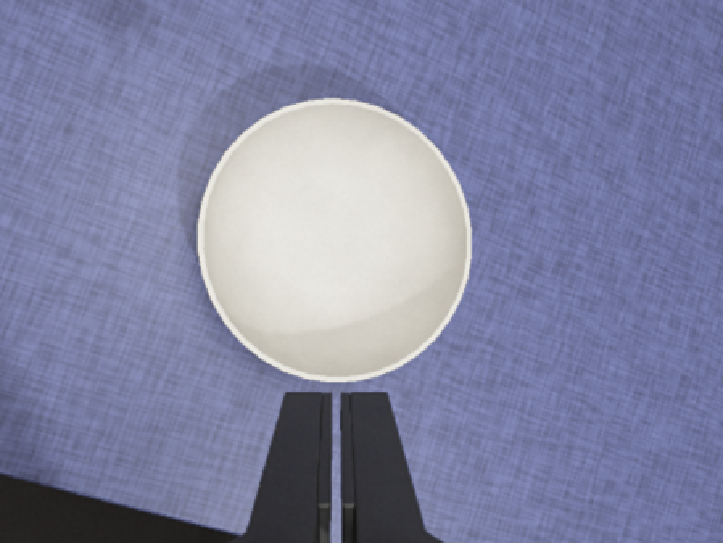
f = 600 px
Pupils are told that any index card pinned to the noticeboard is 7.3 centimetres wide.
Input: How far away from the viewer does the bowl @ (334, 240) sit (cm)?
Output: 43.4
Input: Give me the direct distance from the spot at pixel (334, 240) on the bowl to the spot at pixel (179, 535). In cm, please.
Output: 93
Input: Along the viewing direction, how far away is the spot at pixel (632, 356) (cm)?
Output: 51.2
